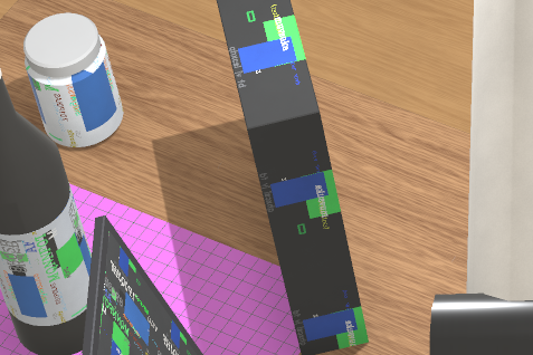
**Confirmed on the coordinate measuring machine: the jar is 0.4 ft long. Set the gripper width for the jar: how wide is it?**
roughly 0.2 ft

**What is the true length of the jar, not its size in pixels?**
0.4 ft

